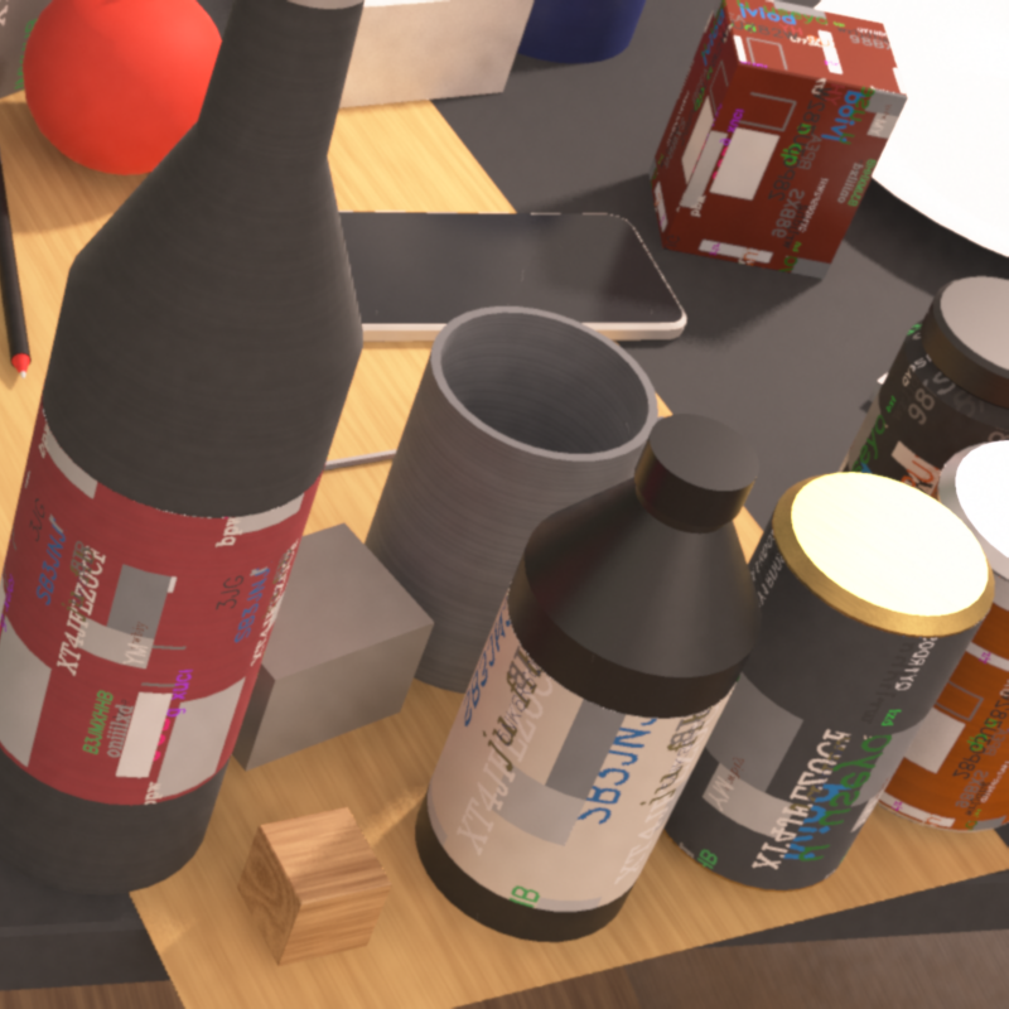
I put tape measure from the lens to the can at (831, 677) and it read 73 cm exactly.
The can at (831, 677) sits 73 cm from the camera.
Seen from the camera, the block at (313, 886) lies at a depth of 72 cm.
